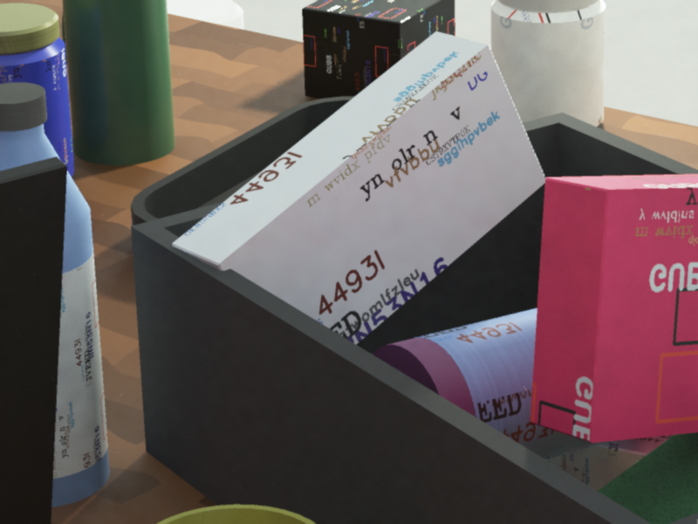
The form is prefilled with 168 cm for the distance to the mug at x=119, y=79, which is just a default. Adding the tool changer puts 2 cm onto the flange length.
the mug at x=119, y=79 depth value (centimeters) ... 154
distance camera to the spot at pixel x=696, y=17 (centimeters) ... 399
